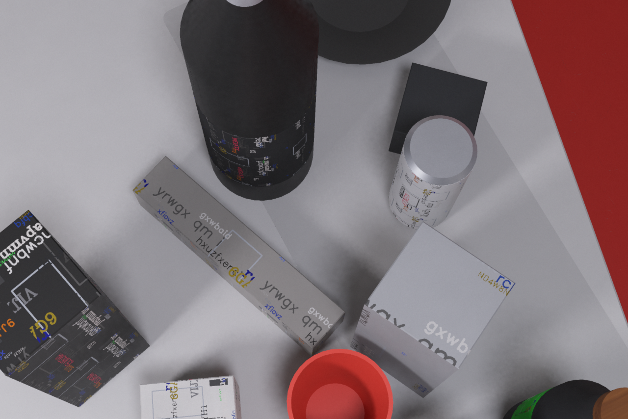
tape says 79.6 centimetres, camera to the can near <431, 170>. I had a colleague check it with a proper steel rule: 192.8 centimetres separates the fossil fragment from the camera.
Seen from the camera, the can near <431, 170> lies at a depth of 79.6 centimetres.
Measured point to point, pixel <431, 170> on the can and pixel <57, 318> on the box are 30.3 centimetres apart.
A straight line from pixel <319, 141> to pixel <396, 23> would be 13.8 centimetres long.
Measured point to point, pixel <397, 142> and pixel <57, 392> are 36.2 centimetres apart.
